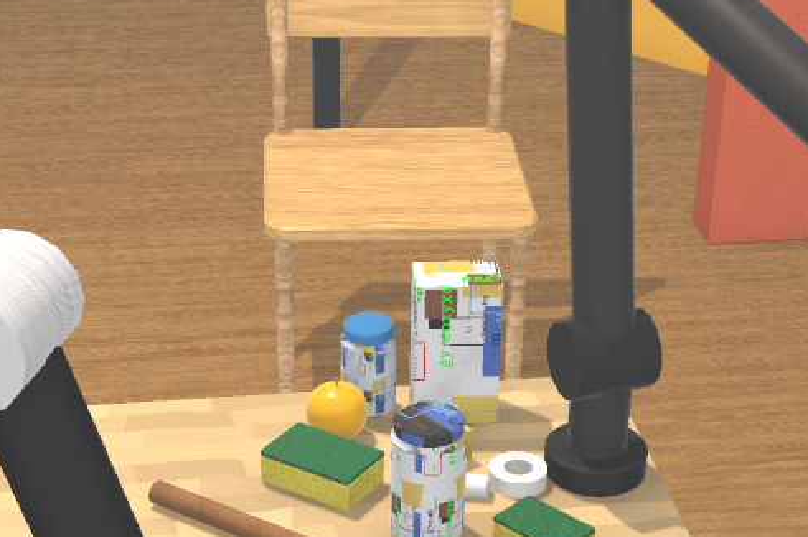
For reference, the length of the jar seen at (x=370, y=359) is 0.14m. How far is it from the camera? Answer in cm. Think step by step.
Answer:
Real size ≈ 14.0 cm (your figure)
Opposite edges: (368, 312), (368, 417)
Size in pixels = 417 − 312 = 105 px
Focal length ≈ 1810 px
Depth = focal length × real size ÷ size in pixels = 1810 × 14.0 ÷ 105 = 241.3 cm
